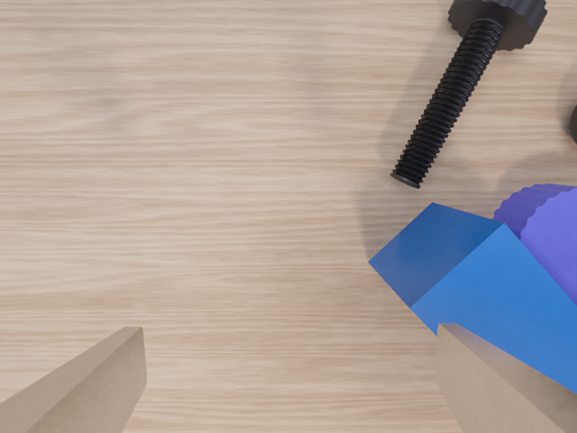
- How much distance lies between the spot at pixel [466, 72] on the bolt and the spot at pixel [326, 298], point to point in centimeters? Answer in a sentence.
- My estimate is 12.9 cm.
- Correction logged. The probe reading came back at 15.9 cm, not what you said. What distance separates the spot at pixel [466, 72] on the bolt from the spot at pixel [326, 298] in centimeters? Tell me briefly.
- Based on your figure, 15.9 cm.
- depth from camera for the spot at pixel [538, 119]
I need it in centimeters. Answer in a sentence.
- That's 23.8 cm.
